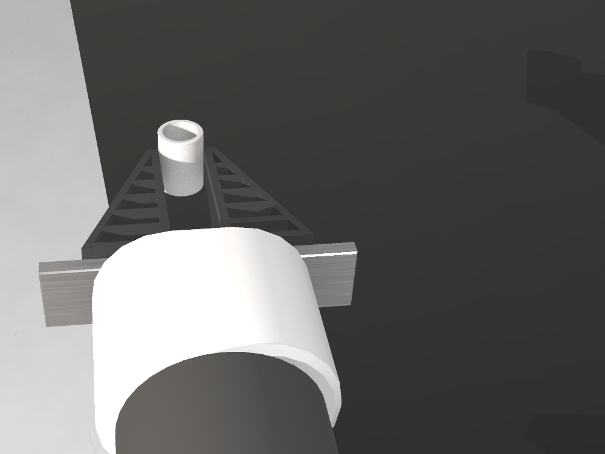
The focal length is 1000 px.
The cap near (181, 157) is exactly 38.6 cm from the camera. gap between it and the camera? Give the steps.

Depth ≈ 38.6 cm (as stated)
Answer: 38.6 cm
